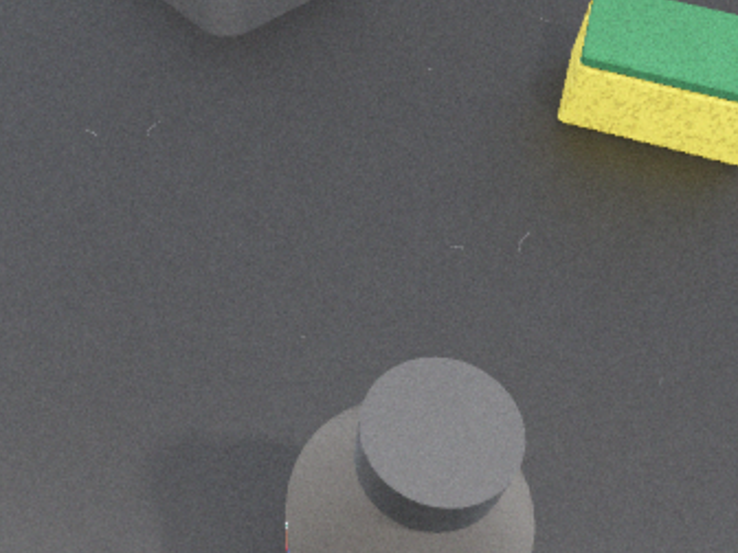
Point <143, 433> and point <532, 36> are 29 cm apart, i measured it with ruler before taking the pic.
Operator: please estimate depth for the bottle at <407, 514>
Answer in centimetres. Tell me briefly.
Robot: The camera is 11.6 centimeters from the bottle at <407, 514>.
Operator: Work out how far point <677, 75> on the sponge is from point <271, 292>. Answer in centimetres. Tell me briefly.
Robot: Straight line: 19.8 centimeters.
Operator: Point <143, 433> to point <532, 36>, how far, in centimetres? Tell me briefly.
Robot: It's 29 centimeters.
